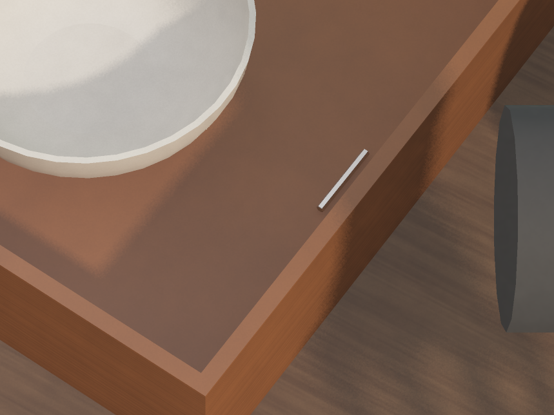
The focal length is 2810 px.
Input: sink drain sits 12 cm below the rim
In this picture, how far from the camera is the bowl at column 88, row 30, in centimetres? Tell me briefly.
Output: The camera is 132 cm from the bowl at column 88, row 30.
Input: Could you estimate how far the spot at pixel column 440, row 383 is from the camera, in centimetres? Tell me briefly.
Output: The depth is 124 cm.
